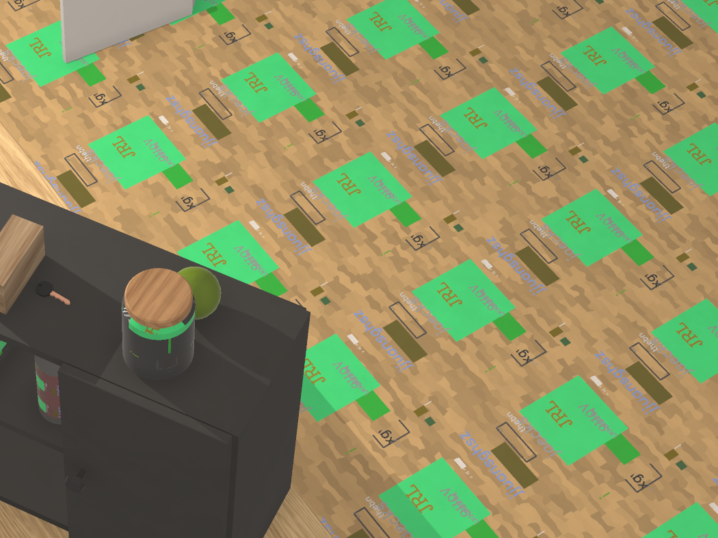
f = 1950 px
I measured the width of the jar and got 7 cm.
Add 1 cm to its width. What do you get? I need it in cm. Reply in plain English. It works out to 8 cm.
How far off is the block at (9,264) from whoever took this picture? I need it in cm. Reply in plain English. 198 cm.
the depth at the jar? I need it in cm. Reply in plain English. 188 cm from the camera.
